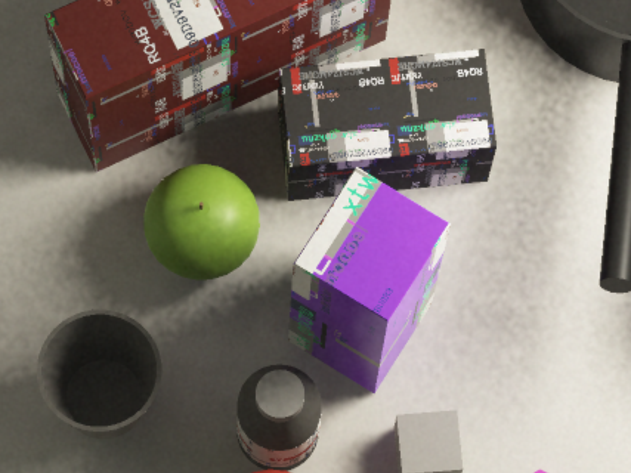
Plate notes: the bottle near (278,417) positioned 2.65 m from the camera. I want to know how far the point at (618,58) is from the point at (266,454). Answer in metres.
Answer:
0.44
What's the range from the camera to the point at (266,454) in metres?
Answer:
2.72
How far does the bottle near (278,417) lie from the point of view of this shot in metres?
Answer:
2.65
